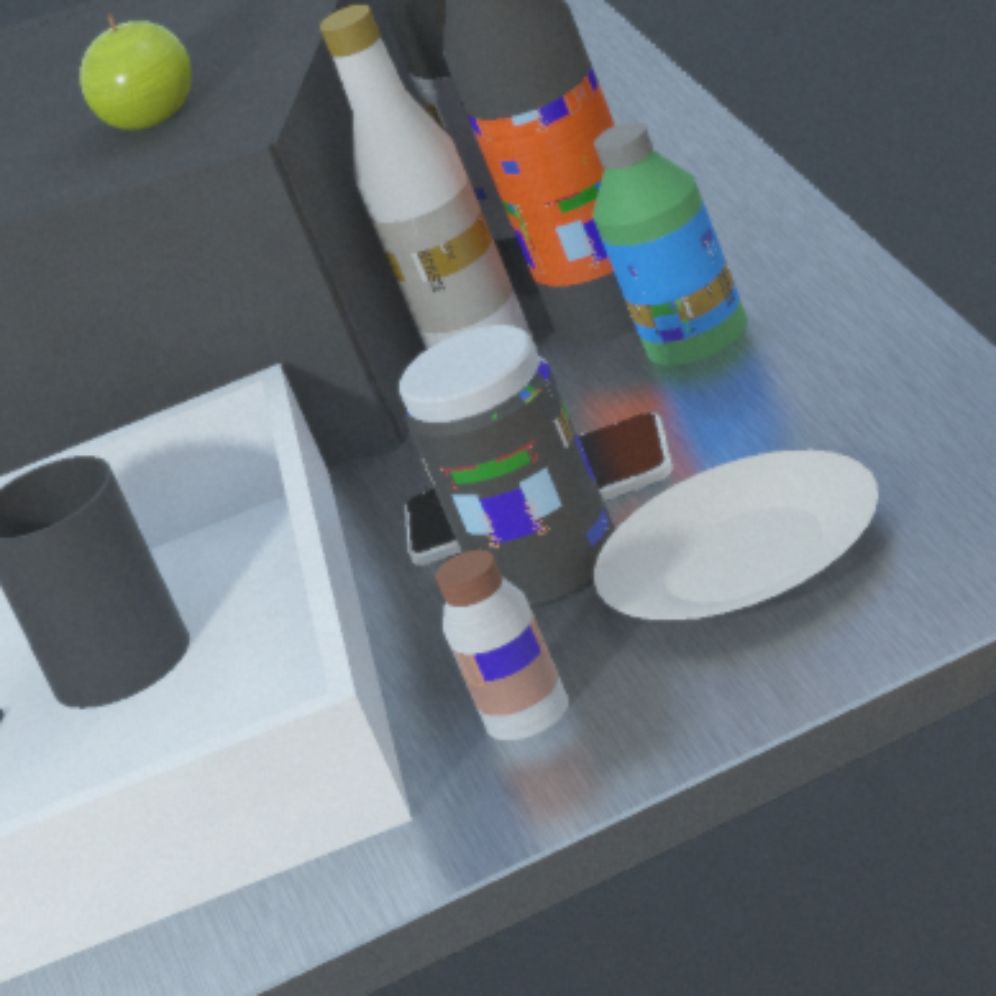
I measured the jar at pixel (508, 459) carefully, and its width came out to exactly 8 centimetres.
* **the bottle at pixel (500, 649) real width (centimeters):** 4
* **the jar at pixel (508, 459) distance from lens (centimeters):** 207
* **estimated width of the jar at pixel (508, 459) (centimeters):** 8
